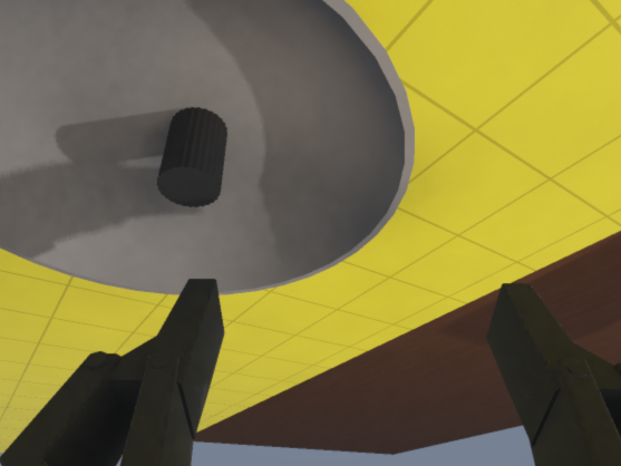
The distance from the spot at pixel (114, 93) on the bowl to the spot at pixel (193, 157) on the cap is 1.5 inches.
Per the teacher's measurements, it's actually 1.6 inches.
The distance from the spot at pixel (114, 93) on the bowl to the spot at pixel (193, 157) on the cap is 1.6 inches.
